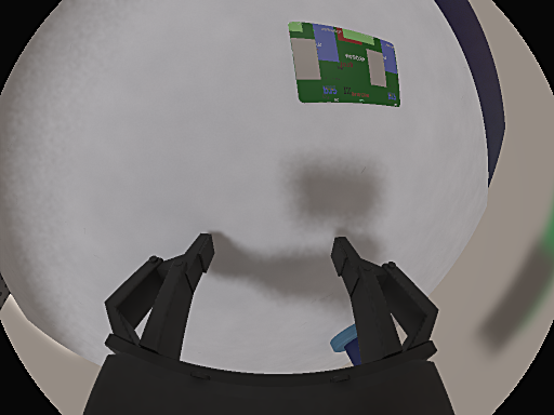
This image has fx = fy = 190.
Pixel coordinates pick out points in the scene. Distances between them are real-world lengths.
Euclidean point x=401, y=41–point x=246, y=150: 6.2 inches
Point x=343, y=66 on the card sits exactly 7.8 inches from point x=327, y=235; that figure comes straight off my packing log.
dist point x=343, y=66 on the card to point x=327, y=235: 7.8 inches
